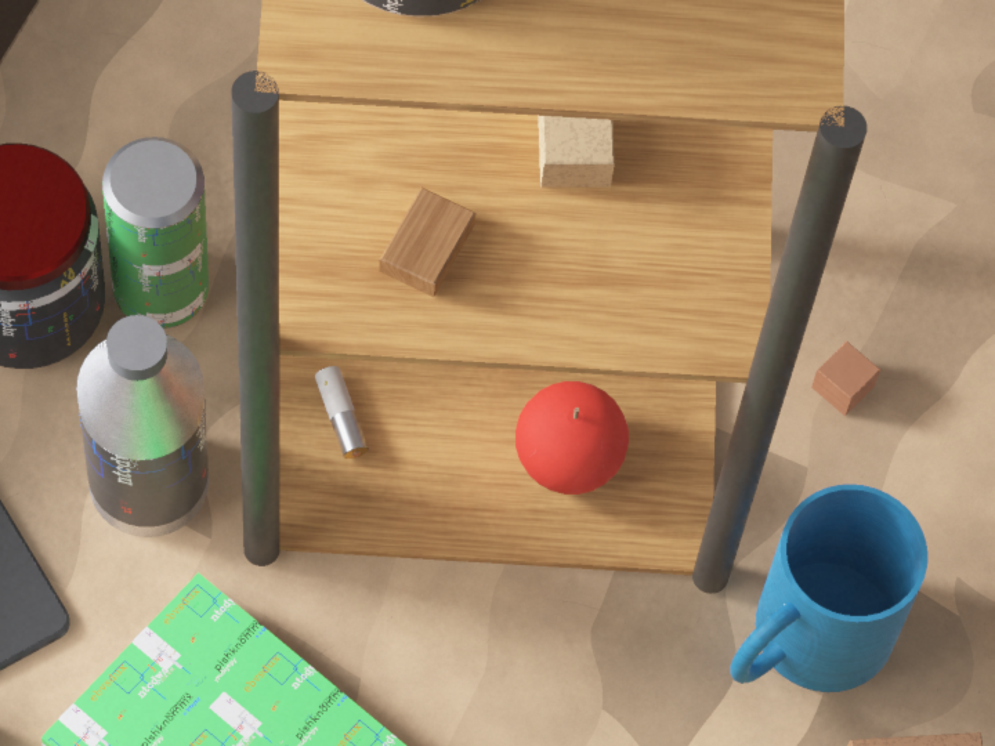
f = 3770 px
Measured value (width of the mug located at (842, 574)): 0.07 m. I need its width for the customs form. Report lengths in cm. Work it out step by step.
Real span = 7.0 cm (your figure)
No estimate is needed, so the answer is 7.0 cm.
